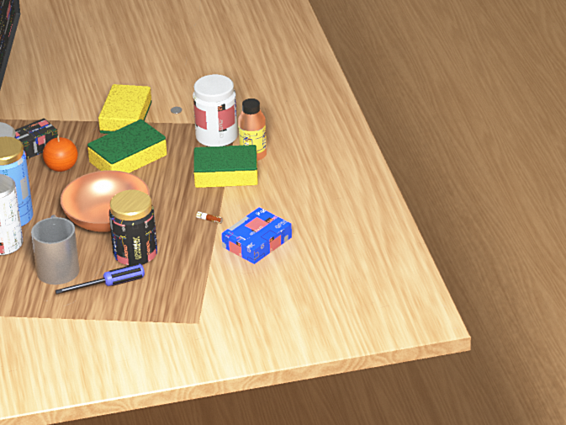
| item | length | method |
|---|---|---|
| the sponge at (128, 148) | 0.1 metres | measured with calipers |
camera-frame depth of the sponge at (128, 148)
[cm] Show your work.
True size = 10.0 cm (your figure)
Edge pixels: (93, 165), (160, 133)
Apparent size = √((160 - 93)² + (165 - 133)²) = 74 px
Focal length ≈ 2090 px
Distance = focal length · true size / apparent size = 2090 · 10.0 / 74 = 282.4 cm
